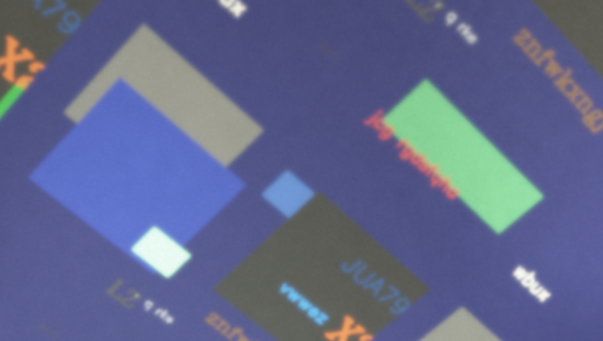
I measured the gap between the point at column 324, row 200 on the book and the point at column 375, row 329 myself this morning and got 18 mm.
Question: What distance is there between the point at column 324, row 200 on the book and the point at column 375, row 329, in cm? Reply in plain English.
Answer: Going straight from the point at column 324, row 200 on the book to the point at column 375, row 329 covers 1.8 cm.

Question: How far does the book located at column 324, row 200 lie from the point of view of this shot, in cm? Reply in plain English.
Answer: The depth at the book located at column 324, row 200 is 9.4 cm.

